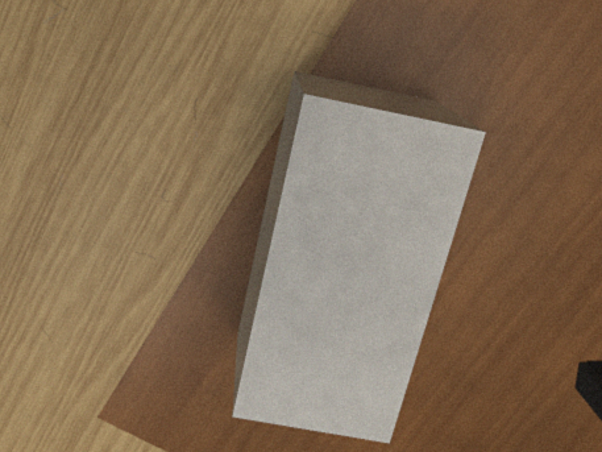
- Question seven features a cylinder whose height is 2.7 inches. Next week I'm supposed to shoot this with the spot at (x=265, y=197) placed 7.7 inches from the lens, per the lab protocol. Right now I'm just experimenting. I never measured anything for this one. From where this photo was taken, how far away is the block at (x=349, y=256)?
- 8.2 inches.
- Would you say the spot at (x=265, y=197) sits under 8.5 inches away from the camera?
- nope
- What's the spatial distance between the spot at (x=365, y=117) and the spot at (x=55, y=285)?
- About 5.7 inches.
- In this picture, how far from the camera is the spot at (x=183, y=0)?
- Depth: 9.3 inches.
